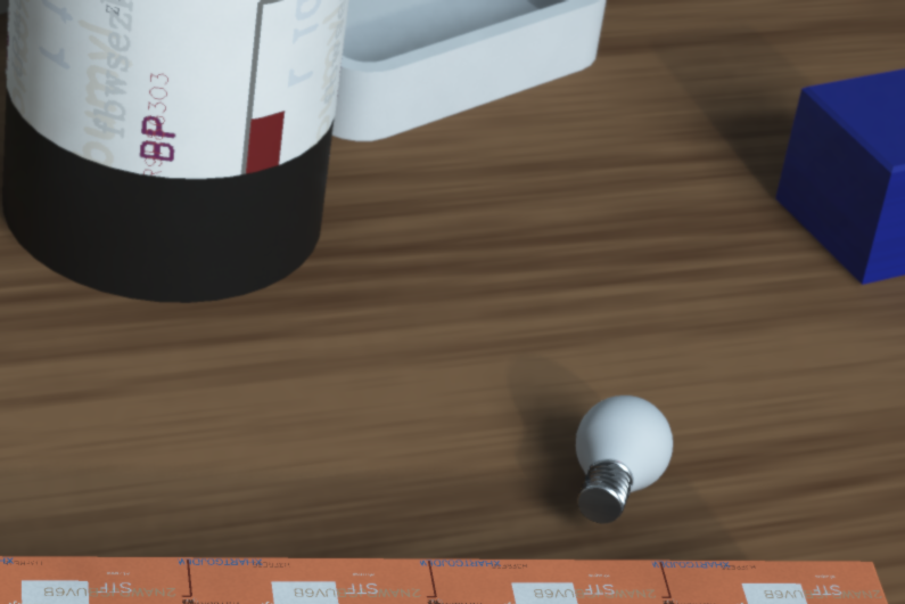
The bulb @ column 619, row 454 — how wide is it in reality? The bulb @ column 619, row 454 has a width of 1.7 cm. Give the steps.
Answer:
Real span = 1.7 cm (from the question)
So the width is 1.7 cm.
